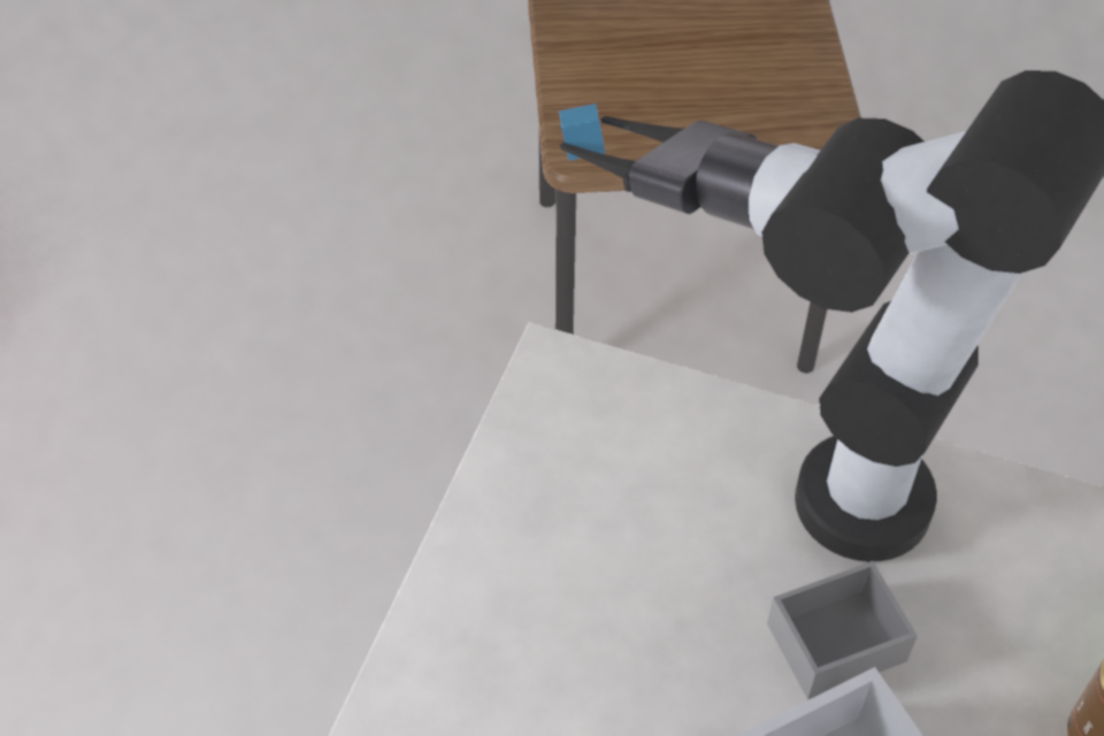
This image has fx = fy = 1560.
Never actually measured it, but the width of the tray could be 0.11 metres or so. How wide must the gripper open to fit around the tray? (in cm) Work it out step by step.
Distance ≈ 136.5 cm
Edges: (782, 651), (899, 606)
Apparent span = √((899 - 782)² + (651 - 606)²) = 125 px
Physical span = distance × apparent span / focal length = 136.5 × 125 / 1560 = 10.9 cm
